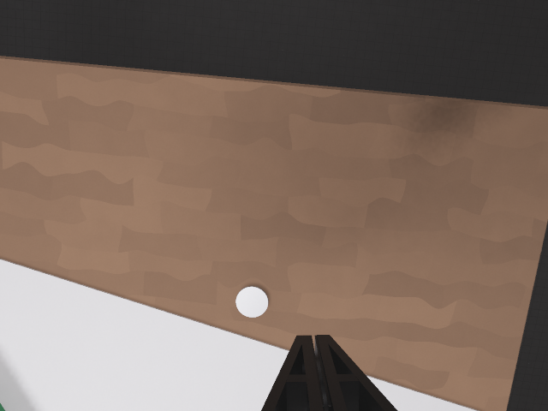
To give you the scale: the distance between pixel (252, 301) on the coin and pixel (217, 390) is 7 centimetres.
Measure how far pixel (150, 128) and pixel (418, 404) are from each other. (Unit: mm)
257 millimeters.
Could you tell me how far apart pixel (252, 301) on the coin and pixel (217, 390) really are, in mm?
70 millimeters.
